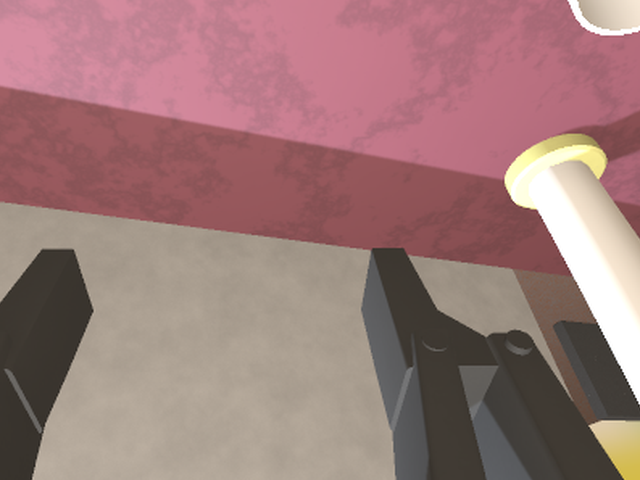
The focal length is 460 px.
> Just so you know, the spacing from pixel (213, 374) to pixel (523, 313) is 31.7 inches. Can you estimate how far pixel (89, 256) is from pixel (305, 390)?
Roughly 19.6 inches
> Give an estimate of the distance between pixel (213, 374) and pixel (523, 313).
31.7 inches
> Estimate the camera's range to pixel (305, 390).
Roughly 34.3 inches
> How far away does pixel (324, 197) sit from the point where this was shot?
Roughly 25.4 inches
